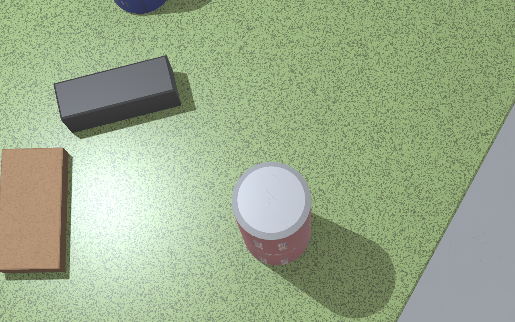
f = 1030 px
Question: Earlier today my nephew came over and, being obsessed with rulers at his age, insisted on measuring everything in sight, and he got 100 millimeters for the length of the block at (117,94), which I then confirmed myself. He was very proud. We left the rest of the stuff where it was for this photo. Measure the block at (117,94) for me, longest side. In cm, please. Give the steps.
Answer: Physical span ≈ 10.0 cm (from the question)
Answer: 10.0 cm
